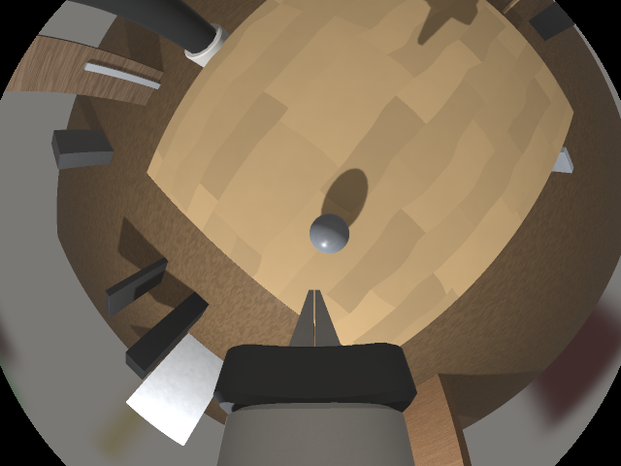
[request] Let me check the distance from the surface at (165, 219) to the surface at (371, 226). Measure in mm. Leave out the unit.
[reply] 1767
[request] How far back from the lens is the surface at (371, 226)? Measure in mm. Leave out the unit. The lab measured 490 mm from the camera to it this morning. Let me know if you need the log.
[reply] 490
